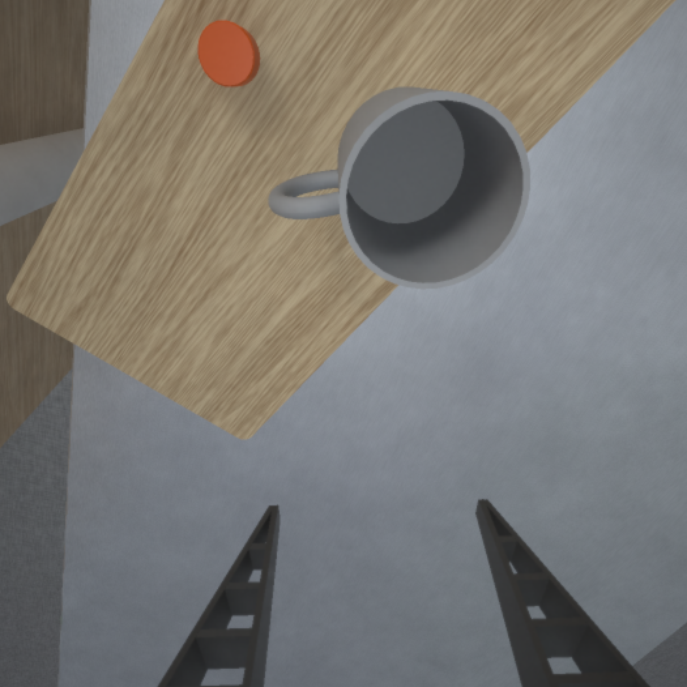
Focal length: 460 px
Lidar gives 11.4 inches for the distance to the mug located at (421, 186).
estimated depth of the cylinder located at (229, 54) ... 9.4 inches
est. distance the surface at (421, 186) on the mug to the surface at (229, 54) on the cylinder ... 5.1 inches
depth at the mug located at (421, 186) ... 11.4 inches
